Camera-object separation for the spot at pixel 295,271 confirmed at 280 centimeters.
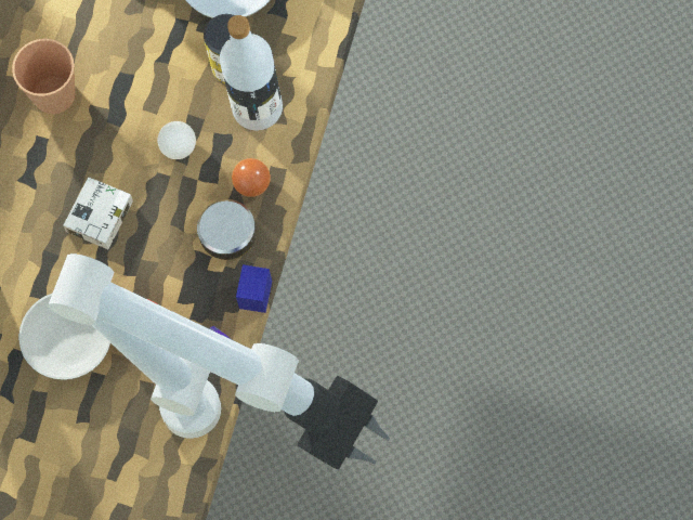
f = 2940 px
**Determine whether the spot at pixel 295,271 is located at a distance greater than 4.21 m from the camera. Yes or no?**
No

